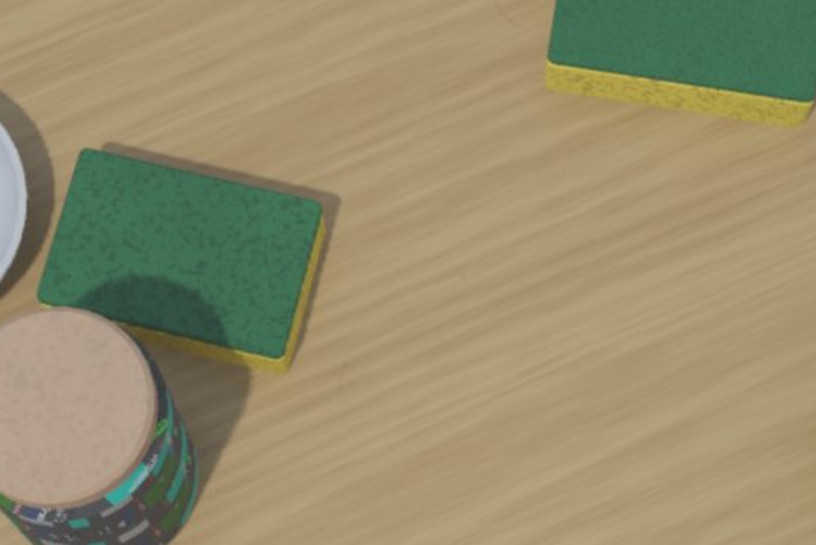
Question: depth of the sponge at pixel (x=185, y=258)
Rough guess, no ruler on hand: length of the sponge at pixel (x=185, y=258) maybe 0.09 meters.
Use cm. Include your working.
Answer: Actual size ≈ 10.2 cm
Opposite edges: (56, 230), (308, 290)
Size in the image = √((308 - 56)² + (290 - 230)²) = 259 px
Focal length ≈ 2490 px
Depth = focal length · actual size / size in the image = 2490 · 10.2 / 259 = 98.1 cm
